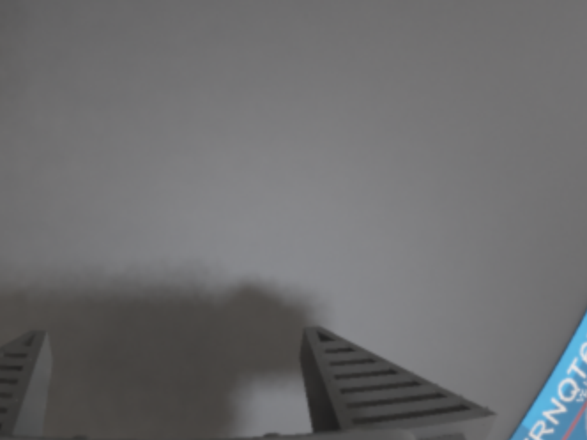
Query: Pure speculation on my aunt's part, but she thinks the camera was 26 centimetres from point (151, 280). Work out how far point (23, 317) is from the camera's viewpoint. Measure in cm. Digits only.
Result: 18
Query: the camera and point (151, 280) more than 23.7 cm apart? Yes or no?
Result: no
